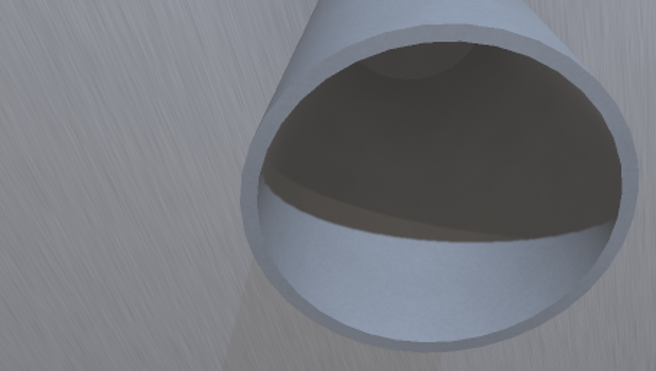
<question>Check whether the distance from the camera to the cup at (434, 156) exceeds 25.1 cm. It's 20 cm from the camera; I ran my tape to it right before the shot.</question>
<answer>No.</answer>
